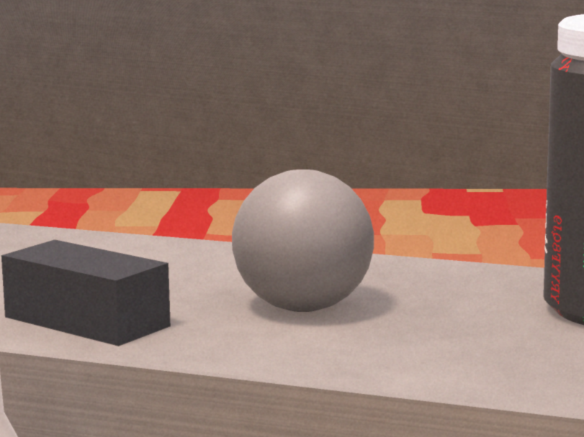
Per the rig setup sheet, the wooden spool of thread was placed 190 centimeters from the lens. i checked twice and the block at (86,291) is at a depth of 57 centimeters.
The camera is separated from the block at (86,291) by 57 centimeters.
